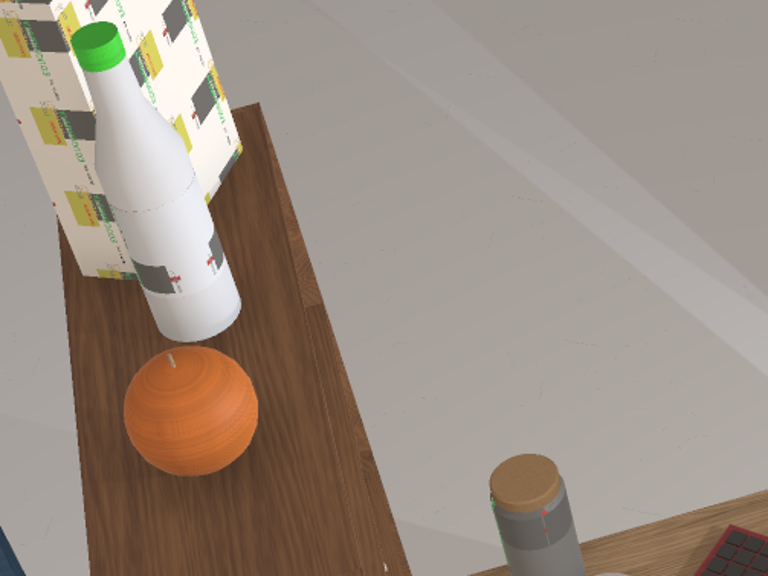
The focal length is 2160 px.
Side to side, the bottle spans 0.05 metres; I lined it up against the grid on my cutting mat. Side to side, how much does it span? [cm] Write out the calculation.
True size = 5.0 cm (from the question)
Answer: 5.0 cm
